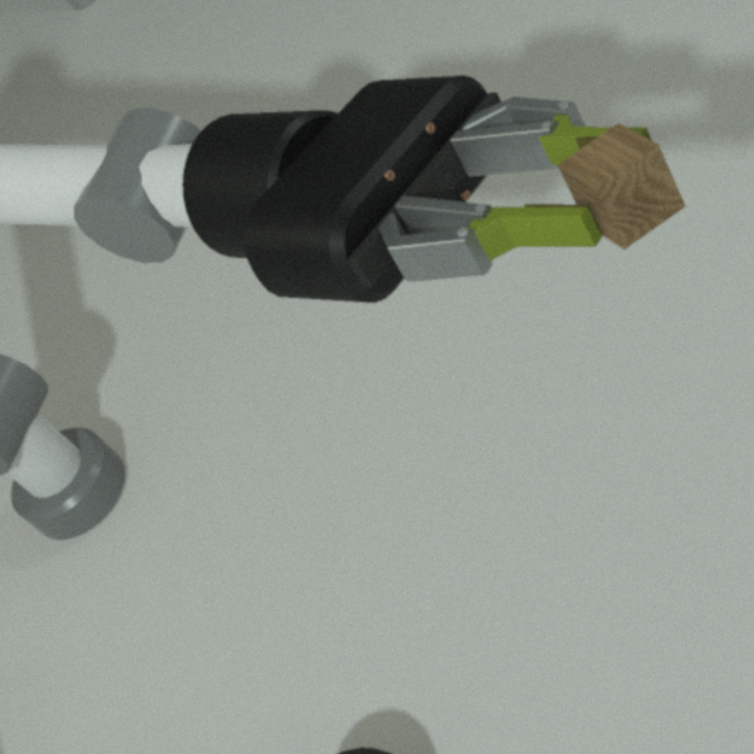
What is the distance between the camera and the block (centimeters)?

It's about 62.8 cm away.

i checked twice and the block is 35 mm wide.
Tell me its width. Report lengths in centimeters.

3.5 cm wide.

